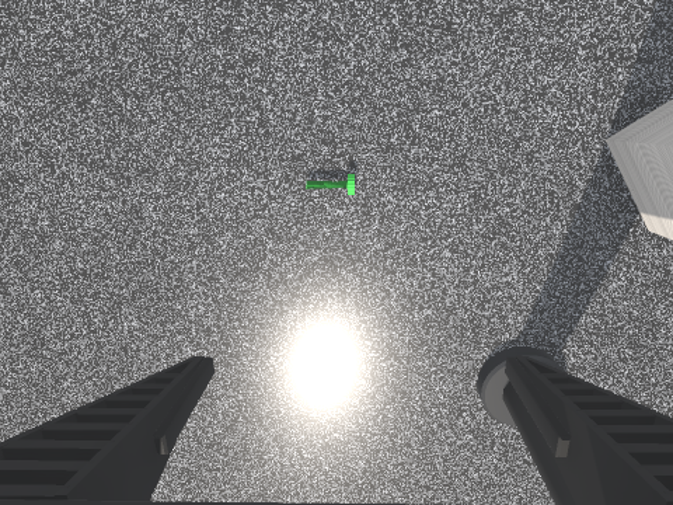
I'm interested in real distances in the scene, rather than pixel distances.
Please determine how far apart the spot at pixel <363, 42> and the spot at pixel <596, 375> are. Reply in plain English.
About 41.2 centimeters, straight-line.
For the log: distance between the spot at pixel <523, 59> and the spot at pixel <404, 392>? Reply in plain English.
Somewhere around 34.7 centimeters.
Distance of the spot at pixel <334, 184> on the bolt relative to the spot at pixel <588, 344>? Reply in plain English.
roughly 31.4 centimeters
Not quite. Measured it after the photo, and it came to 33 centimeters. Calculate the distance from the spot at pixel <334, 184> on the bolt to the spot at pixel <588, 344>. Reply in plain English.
33 centimeters
